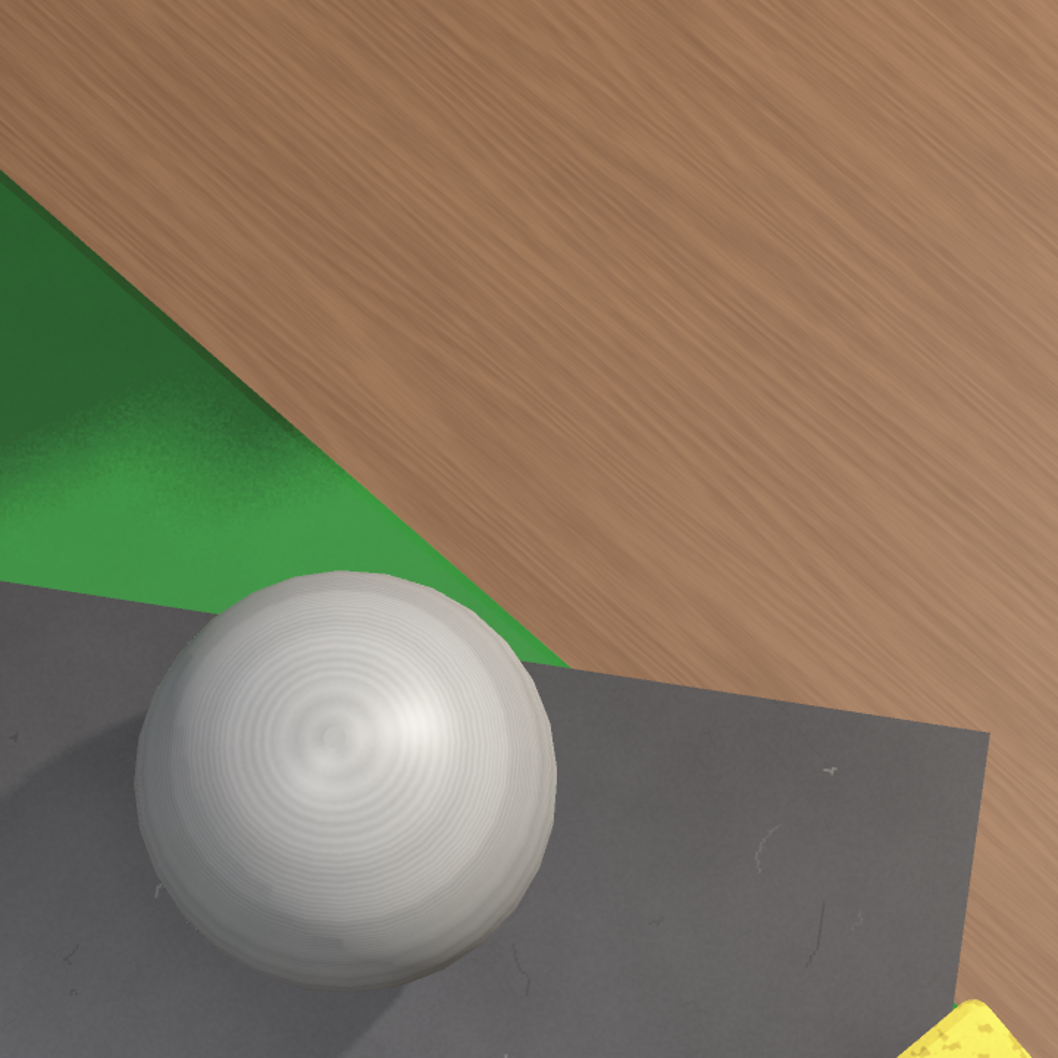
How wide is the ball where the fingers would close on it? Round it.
0.07 metres

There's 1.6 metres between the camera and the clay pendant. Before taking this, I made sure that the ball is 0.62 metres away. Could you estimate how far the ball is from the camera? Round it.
0.62 metres

